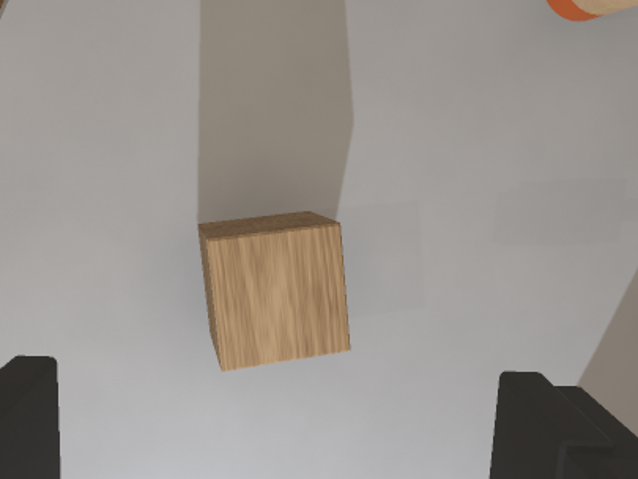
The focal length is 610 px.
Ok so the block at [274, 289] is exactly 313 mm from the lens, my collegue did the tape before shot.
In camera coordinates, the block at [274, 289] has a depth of 313 mm.
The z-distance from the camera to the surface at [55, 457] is 130 mm.
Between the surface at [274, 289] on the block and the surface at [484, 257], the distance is 173 mm.
